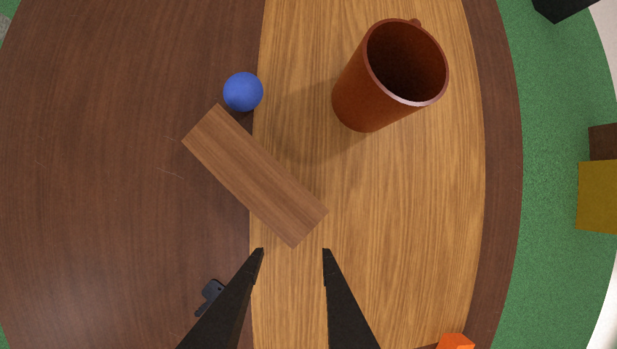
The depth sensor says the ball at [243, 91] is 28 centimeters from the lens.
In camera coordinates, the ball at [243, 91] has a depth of 28 centimeters.
